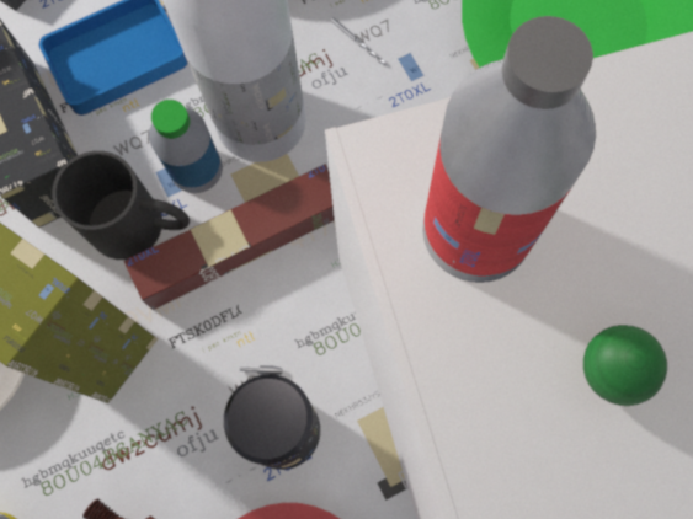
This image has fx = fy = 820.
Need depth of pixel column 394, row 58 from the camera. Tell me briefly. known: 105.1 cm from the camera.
Using the given value, 105.1 cm.

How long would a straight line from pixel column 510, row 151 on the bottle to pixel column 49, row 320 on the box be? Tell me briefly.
Straight line: 44.5 cm.

